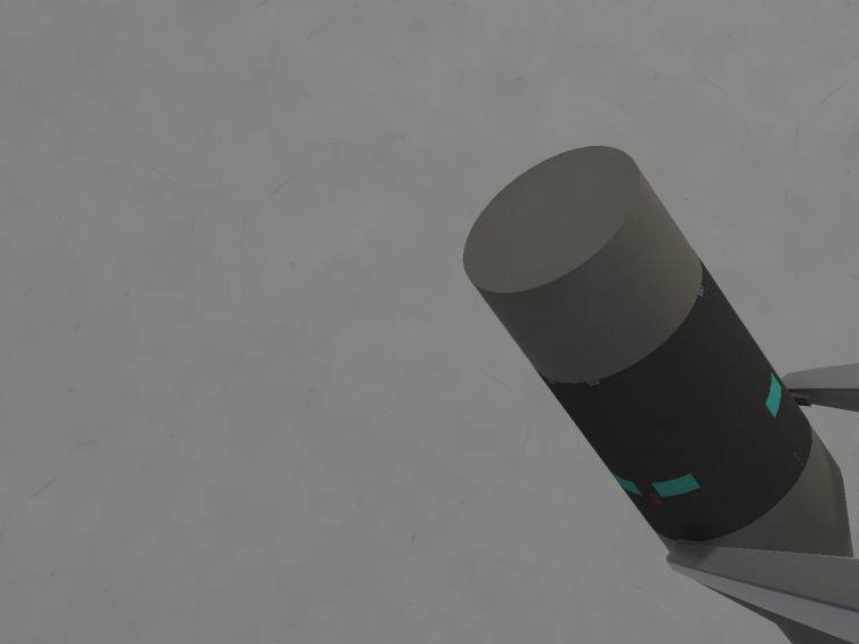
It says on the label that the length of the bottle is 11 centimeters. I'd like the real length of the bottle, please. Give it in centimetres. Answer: 11 centimeters
